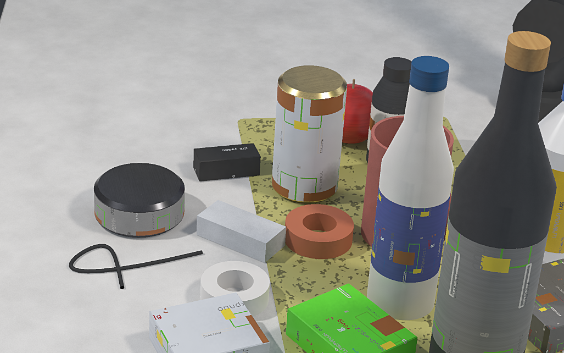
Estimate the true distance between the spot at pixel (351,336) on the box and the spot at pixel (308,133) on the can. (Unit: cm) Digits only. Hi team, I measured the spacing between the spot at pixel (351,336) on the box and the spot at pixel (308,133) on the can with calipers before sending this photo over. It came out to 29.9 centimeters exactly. 29.9
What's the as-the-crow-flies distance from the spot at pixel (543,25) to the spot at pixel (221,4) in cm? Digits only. 56.3
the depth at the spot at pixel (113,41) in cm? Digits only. 188.6
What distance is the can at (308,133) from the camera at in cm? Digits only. 148.2
